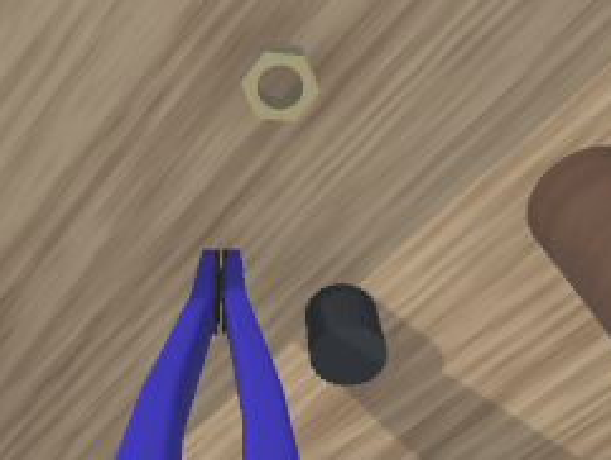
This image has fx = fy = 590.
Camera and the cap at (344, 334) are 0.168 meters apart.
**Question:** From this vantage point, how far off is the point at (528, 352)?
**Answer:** 0.2 meters.

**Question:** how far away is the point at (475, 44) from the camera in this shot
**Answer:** 0.147 meters.

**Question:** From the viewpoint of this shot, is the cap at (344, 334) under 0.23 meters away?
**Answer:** Yes.

